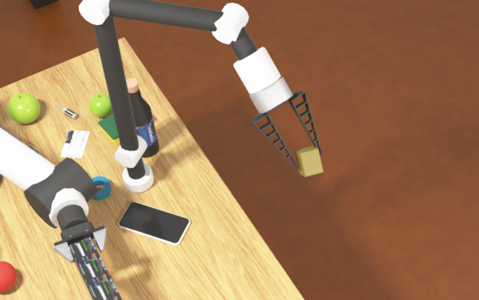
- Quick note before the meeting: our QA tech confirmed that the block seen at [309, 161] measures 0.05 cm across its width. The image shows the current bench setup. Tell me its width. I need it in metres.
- That 0.05 cm doesn't fit this picture. I'd estimate 0.05 metres.
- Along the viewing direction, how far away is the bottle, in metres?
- I'd say 1.92 metres.
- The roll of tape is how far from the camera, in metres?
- It's about 1.95 metres away.
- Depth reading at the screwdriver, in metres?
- Around 2.11 metres.
